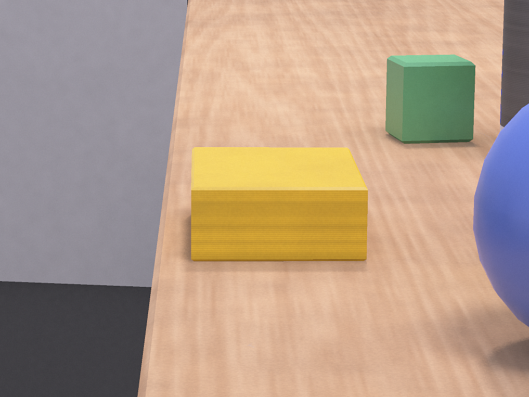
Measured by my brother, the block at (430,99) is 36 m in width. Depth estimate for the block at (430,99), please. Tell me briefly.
That's 717 mm.
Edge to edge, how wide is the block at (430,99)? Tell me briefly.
36 m can't be right. It looks like about 36 mm.
